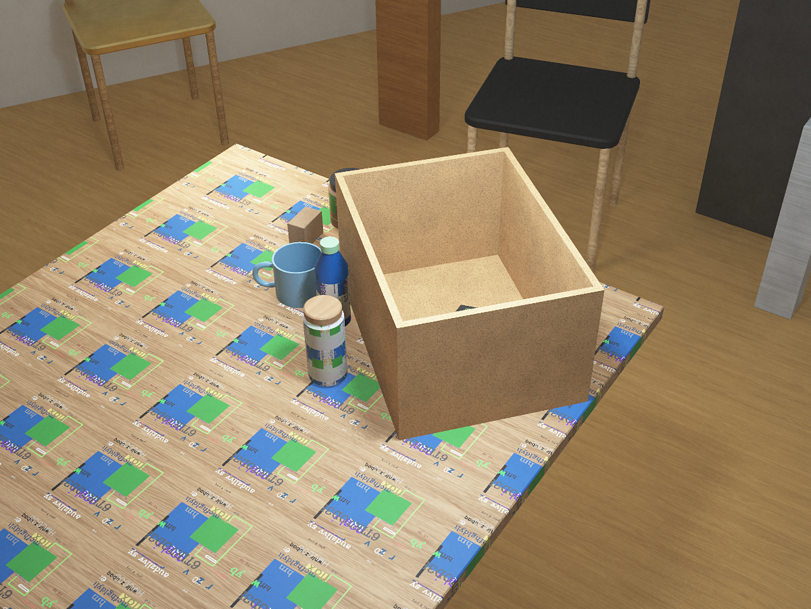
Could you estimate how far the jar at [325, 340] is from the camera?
1.51 metres
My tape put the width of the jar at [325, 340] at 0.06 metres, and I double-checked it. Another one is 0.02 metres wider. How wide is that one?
0.08 metres
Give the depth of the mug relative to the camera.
1.69 metres
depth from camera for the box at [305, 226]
1.82 metres
